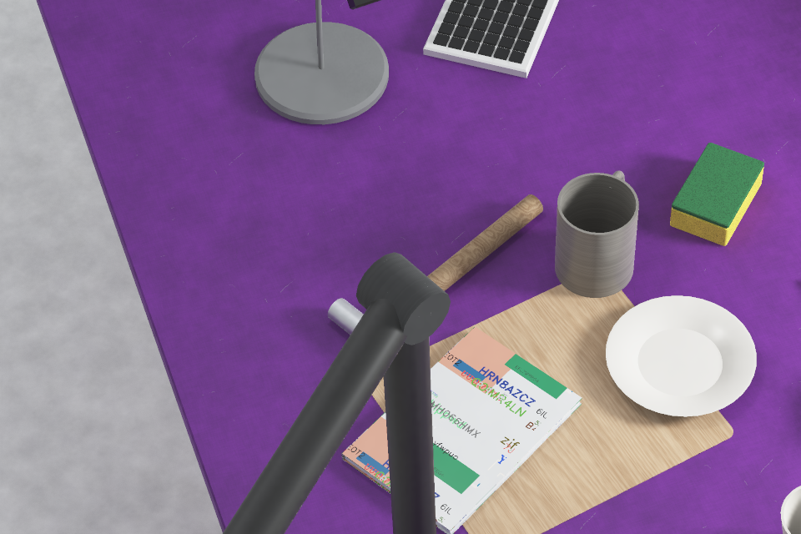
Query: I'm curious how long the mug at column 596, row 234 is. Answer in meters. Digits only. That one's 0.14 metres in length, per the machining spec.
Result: 0.14
